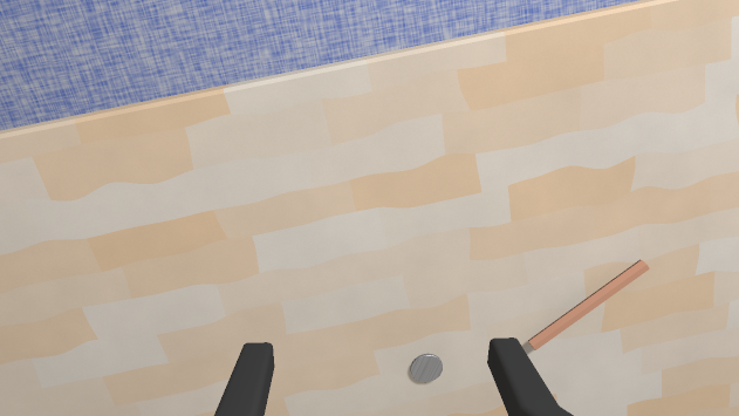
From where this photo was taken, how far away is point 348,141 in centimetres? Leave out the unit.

25.7

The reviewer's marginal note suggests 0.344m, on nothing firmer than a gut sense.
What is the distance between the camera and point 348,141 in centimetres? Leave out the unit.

25.7

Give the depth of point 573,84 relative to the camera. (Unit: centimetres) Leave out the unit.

25.8

